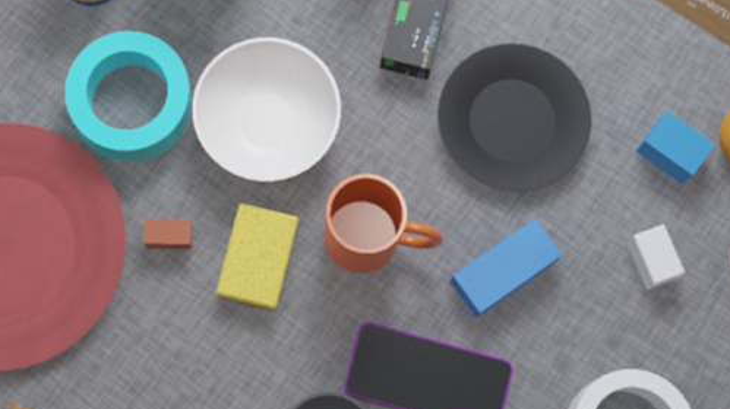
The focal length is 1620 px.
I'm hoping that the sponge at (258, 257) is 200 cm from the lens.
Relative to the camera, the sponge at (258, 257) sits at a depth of 147 cm.
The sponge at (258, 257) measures 6 cm across.
